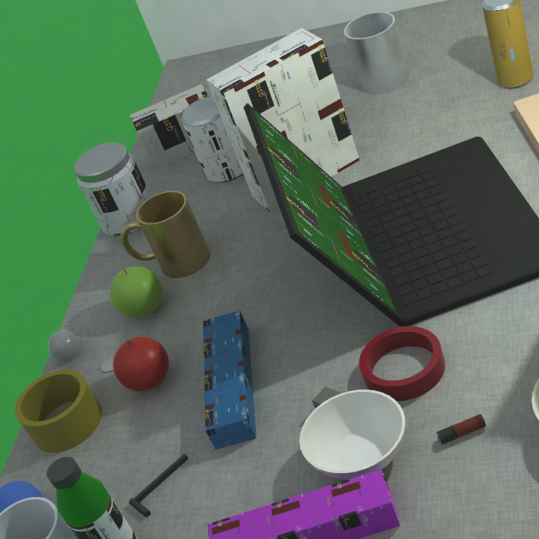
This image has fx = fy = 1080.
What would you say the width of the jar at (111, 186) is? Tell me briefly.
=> Around 0.09 metres across.
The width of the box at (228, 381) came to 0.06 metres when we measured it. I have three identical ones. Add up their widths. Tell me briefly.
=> It works out to 0.18 metres.
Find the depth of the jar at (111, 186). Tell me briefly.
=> Depth: 1.65 metres.
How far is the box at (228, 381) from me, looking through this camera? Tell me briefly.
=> The camera is 1.34 metres from the box at (228, 381).
